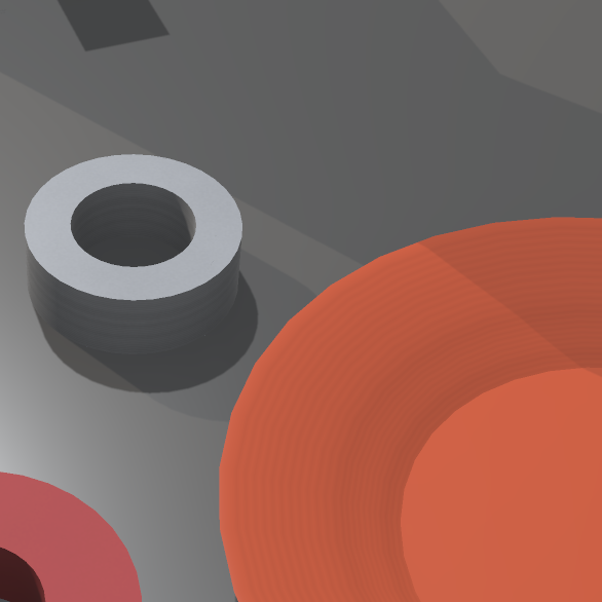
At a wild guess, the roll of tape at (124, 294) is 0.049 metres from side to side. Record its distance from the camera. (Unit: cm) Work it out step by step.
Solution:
True size ≈ 5.3 cm
Opposite edges: (26, 254), (239, 254)
Size in pixels = 239 - 26 = 213 px
Focal length ≈ 1630 px
Depth = focal length · true size / size in pixels = 1630 · 5.3 / 213 = 40.6 cm
